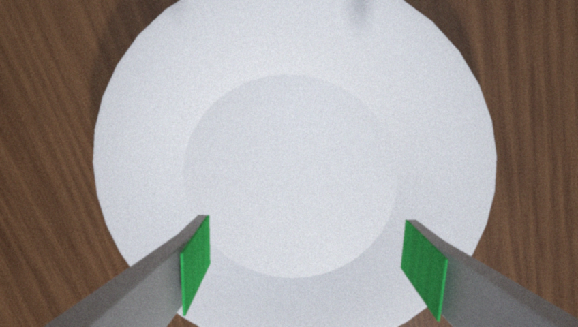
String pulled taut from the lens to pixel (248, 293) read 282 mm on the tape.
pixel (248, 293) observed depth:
282 mm
